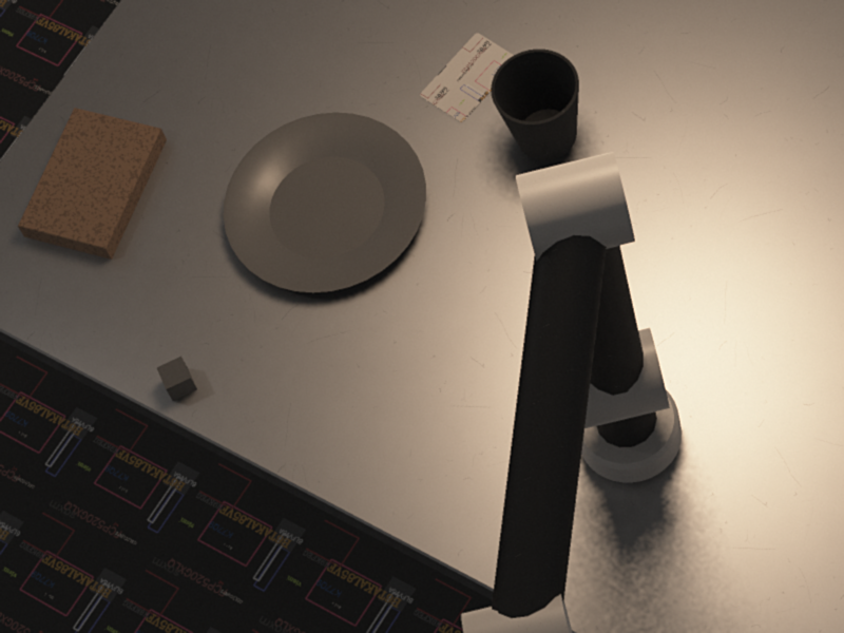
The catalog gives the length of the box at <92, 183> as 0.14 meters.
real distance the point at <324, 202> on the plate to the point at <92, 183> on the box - 0.23 meters
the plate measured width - 0.19 meters
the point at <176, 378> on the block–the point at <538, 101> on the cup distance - 0.43 meters
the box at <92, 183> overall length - 0.14 meters
